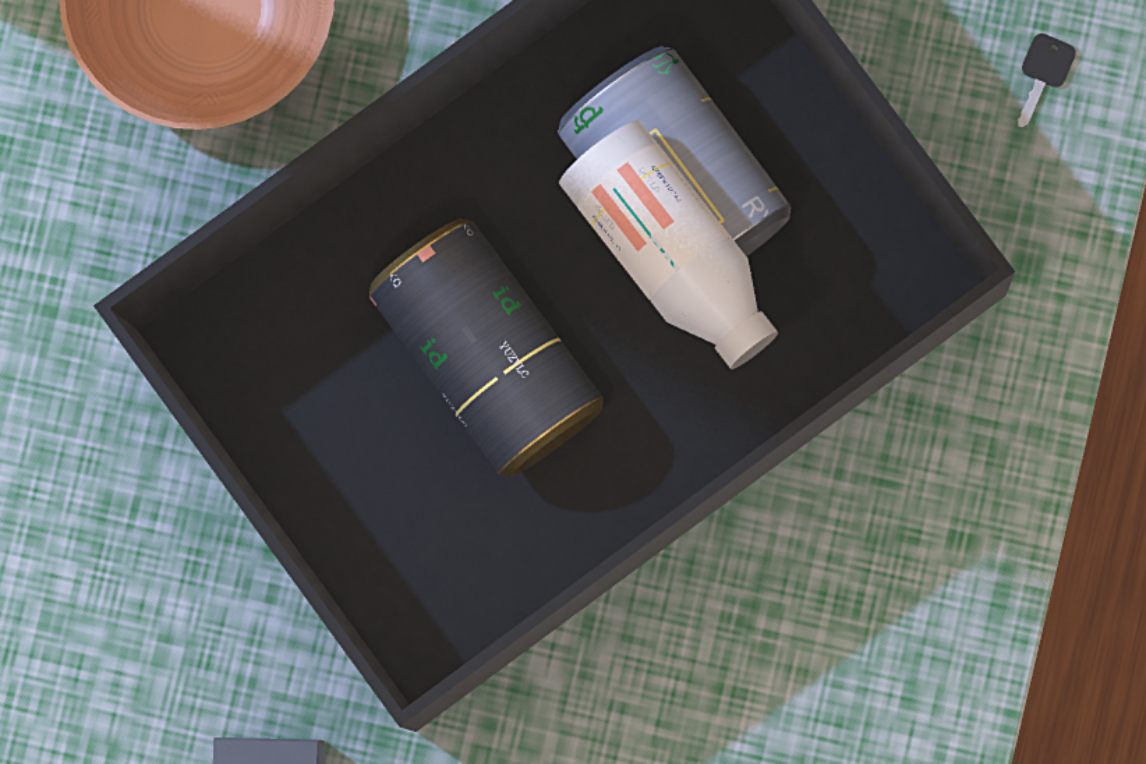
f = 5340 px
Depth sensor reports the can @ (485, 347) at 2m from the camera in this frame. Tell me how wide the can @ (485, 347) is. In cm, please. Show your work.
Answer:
Distance ~ 200.0 cm (your figure)
Endpoints: (434, 384), (538, 308)
Size in pixels = sqrt((538 - 434)**2 + (384 - 308)**2) = 129 px
Actual size = distance * size in pixels / focal length = 200.0 * 129 / 5340 = 4.8 cm
